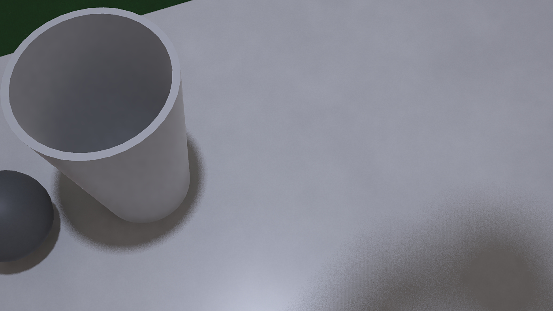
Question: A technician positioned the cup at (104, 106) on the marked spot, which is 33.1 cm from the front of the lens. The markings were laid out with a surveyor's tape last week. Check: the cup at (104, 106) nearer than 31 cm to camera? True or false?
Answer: False

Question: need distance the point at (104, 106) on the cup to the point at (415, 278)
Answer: Approximately 20.2 cm

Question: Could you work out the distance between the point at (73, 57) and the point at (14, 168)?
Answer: Approximately 11.6 cm

